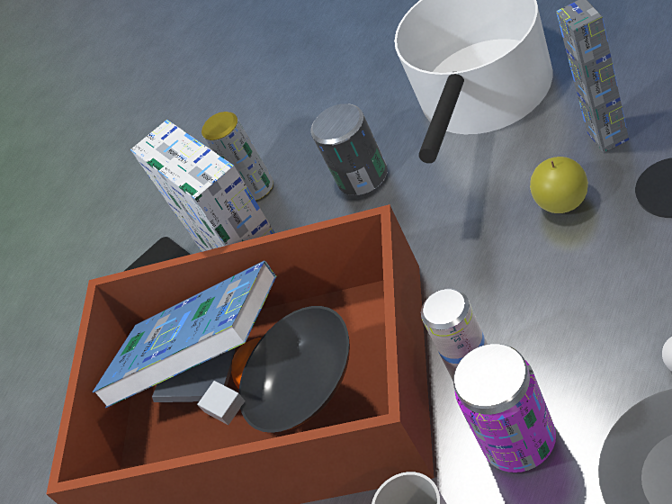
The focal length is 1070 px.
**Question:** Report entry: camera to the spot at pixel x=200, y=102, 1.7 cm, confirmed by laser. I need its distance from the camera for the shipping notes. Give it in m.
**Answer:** 1.7 cm can't be right. It looks like about 1.74 meters.

